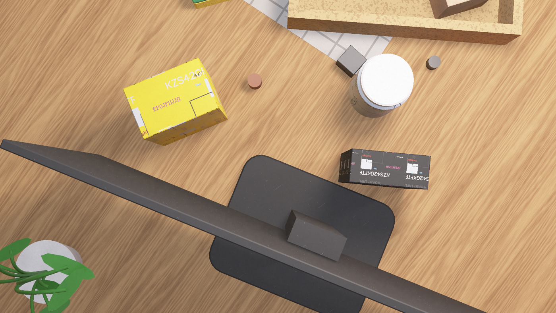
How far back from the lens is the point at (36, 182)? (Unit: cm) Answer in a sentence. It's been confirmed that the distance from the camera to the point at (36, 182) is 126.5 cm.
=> You said it's 126.5 cm.
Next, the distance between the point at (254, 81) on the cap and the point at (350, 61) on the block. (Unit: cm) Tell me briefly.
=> Straight line: 15.6 cm.
